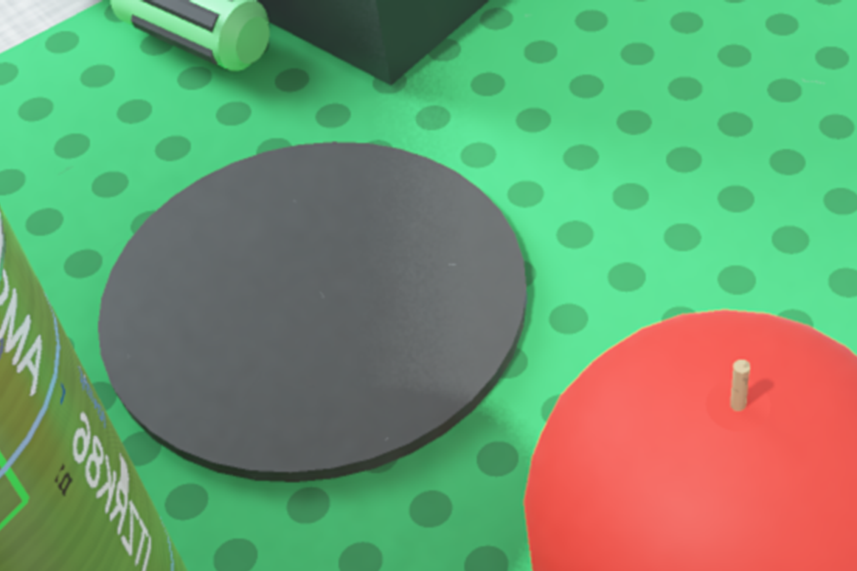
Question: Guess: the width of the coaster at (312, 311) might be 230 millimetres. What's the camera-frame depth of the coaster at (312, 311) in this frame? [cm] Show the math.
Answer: Physical span ≈ 9.2 cm
Opposite edges: (110, 379), (517, 244)
Span in pixels = √((517 − 110)² + (379 − 244)²) = 429 px
Focal length ≈ 1460 px
Distance from the camera = focal length × physical span / span in pixels = 1460 × 9.2 / 429 = 31.3 cm
